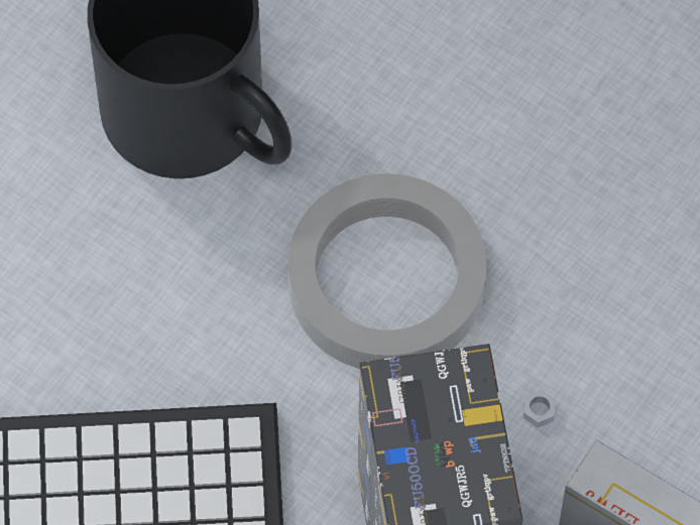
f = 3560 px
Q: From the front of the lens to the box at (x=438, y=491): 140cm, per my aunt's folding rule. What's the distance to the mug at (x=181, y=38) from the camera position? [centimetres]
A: roughly 162 centimeters
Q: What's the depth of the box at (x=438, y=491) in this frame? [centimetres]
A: 140 centimeters
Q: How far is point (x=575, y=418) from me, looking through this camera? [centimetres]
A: roughly 155 centimeters
